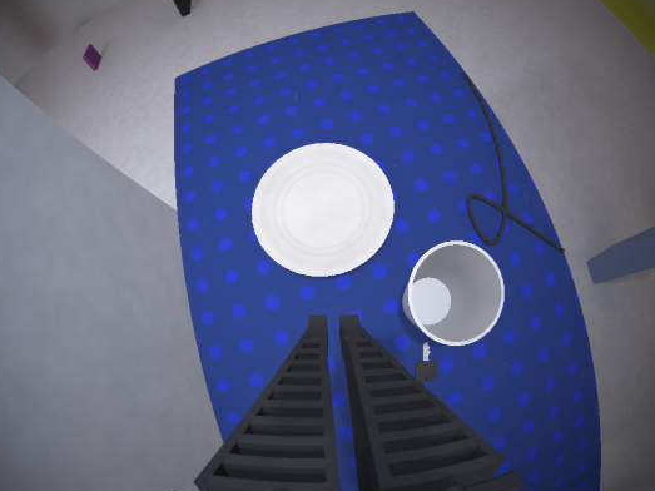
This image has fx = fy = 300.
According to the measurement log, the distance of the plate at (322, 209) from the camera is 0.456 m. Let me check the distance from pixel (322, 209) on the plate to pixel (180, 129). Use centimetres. around 35.5 cm
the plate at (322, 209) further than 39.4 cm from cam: yes
